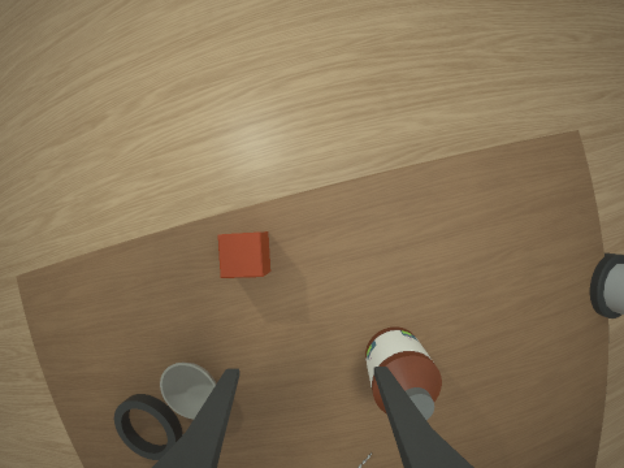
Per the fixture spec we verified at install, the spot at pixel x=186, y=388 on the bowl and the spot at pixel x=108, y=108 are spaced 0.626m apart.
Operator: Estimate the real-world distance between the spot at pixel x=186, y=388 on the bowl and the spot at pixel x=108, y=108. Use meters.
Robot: 0.626
